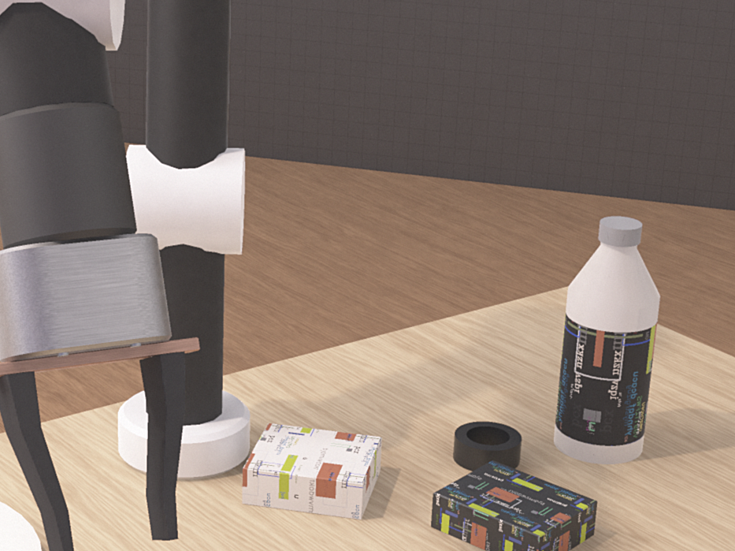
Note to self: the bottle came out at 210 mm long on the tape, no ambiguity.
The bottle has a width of 75 mm.
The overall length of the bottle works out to 210 mm.
